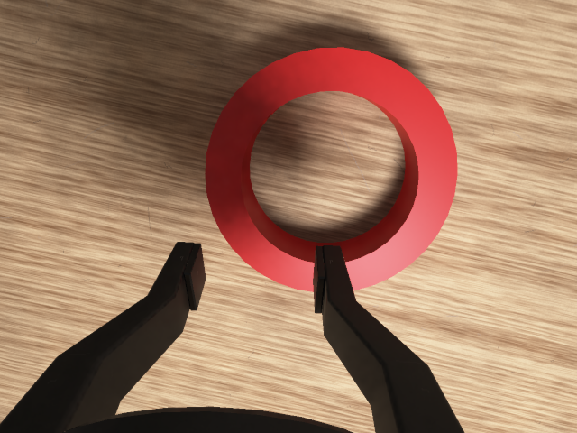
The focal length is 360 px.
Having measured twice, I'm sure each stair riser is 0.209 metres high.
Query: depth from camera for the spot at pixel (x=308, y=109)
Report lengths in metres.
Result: 0.17 metres
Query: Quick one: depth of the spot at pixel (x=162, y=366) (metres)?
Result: 0.227 metres
